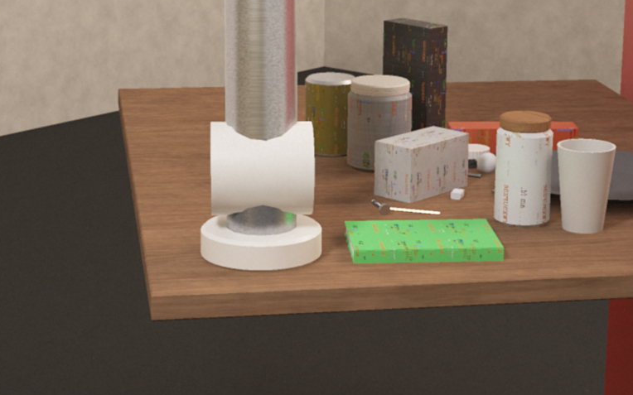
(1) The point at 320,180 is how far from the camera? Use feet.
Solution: Looks like 7.2 feet.
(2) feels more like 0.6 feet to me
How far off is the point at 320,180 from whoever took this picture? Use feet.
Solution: Approximately 7.2 feet.
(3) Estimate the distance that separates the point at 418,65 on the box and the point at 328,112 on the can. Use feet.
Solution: ~0.5 feet
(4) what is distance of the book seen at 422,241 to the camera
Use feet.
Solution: Maybe 6.1 feet.
